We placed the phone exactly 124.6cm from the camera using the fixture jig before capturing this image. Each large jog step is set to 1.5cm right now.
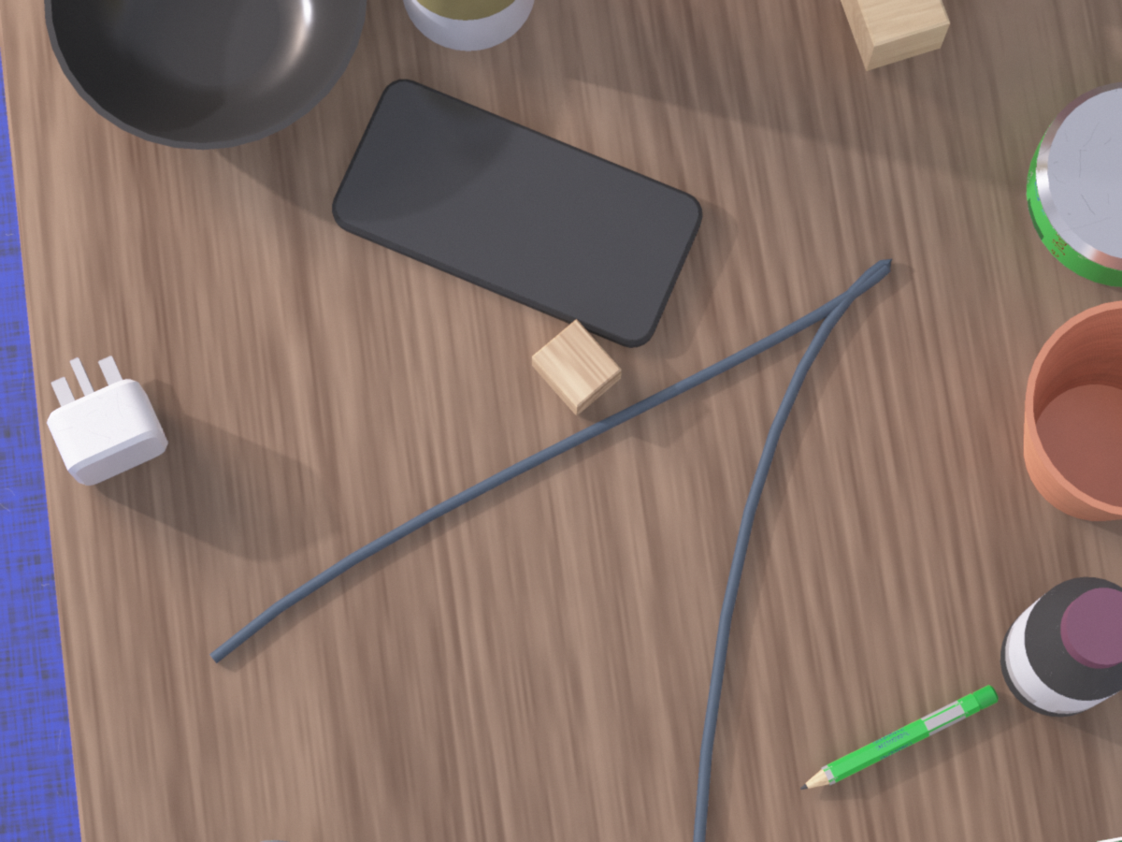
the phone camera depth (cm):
124.6
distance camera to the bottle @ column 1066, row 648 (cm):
112
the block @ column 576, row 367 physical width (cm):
3.1
